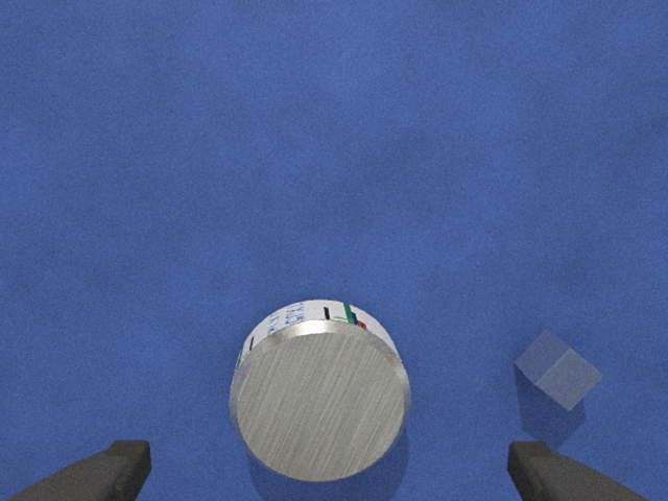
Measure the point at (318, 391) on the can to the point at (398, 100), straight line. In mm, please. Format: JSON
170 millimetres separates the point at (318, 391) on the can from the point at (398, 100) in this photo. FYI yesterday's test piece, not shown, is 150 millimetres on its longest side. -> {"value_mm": 170}
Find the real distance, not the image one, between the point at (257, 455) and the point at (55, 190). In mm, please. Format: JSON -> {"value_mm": 189}
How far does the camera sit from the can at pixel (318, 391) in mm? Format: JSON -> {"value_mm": 281}
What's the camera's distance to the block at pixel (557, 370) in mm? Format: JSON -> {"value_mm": 302}
